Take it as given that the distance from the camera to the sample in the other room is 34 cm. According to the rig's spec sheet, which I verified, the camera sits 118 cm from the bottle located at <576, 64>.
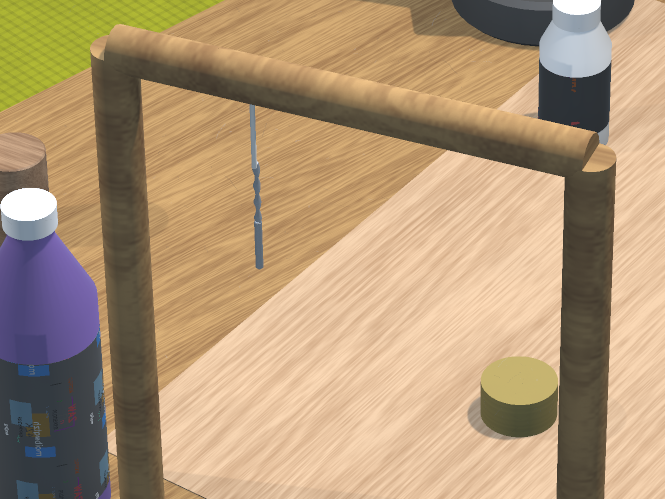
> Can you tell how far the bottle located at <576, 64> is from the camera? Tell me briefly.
In camera coordinates, the bottle located at <576, 64> has a depth of 118 cm.
